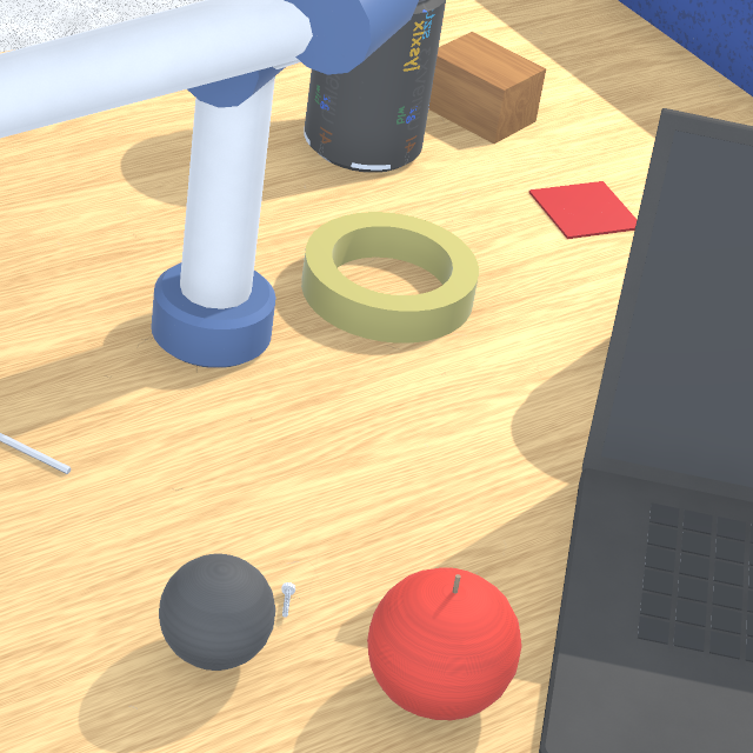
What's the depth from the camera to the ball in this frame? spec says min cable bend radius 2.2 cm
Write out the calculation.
Real span ≈ 5.5 cm
Edges: (159, 612), (274, 612)
Span in the image = 274 - 159 = 115 px
Focal length ≈ 2070 px
Depth = focal length * real span / span in the image = 2070 * 5.5 / 115 = 99.0 cm
